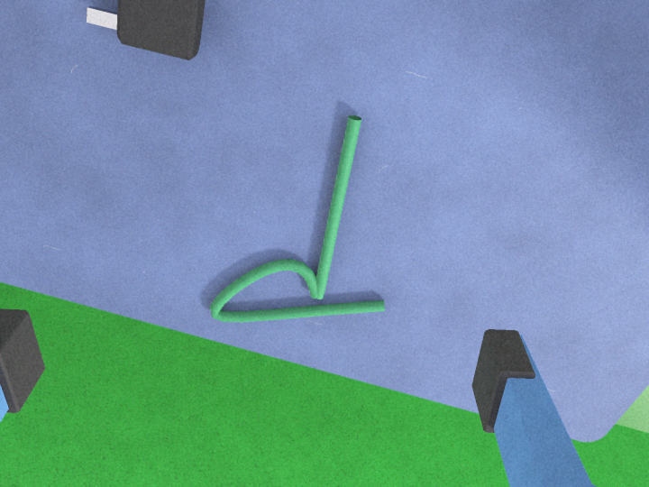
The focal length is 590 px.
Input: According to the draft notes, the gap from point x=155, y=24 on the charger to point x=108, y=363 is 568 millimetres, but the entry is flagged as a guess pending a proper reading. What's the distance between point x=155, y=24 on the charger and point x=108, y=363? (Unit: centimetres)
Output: 58.1cm.
